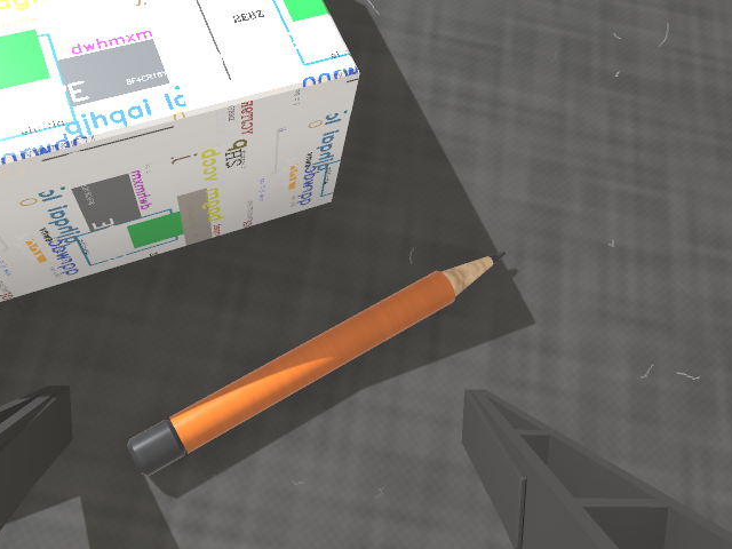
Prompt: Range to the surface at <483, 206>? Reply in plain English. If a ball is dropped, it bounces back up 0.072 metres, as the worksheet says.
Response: Roughly 0.199 metres from the viewpoint.

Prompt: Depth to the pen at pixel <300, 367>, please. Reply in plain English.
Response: 0.161 metres, roughly.

